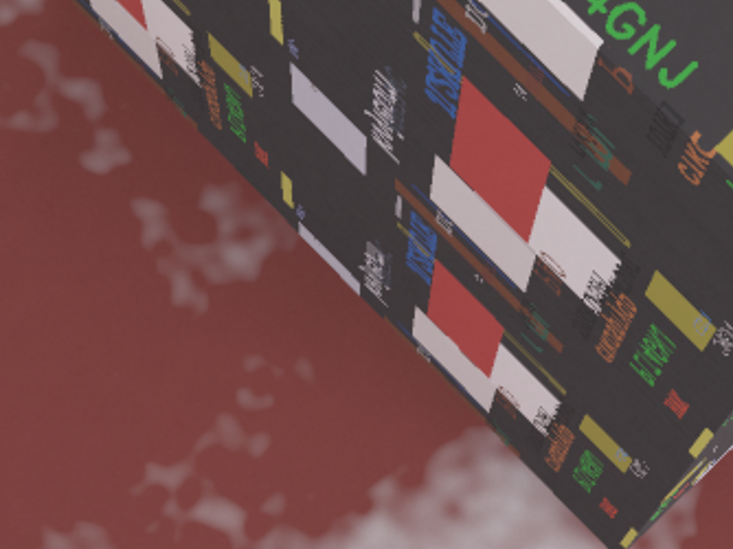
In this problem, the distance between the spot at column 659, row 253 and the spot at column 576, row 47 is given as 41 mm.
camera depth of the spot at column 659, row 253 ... 308 mm
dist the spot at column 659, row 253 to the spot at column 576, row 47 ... 41 mm
